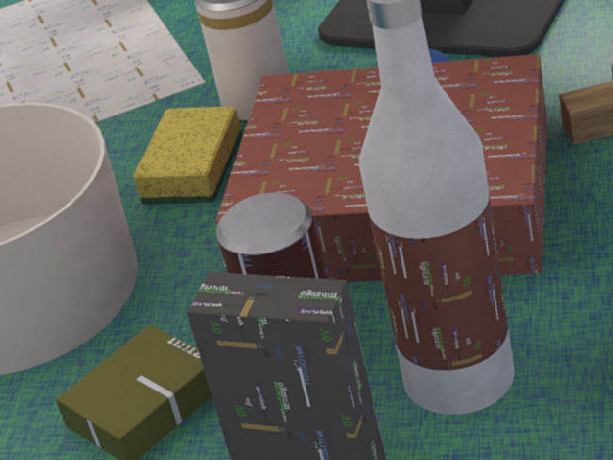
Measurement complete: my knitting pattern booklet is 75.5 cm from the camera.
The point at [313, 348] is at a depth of 85.4 cm.
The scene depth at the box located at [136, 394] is 102.8 cm.
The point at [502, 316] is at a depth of 97.5 cm.
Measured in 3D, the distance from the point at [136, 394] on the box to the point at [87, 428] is 4 cm.
